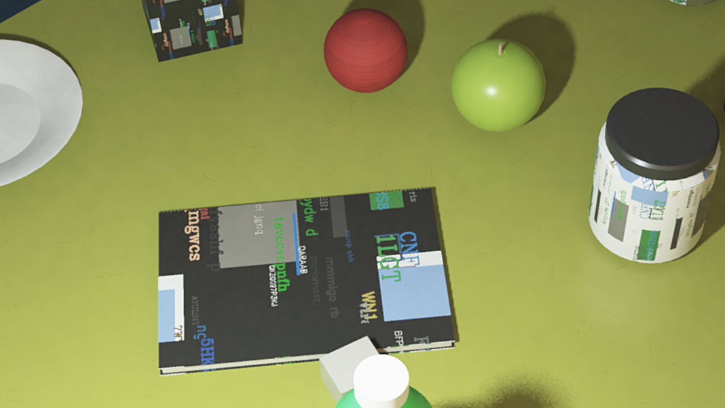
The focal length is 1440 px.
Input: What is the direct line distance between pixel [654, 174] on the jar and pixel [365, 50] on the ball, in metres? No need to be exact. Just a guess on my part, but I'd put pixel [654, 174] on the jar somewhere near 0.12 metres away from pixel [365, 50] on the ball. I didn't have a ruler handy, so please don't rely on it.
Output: 0.26 metres
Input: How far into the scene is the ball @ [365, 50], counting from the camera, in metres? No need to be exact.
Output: 1.11 metres
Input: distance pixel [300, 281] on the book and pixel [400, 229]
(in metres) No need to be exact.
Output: 0.09 metres
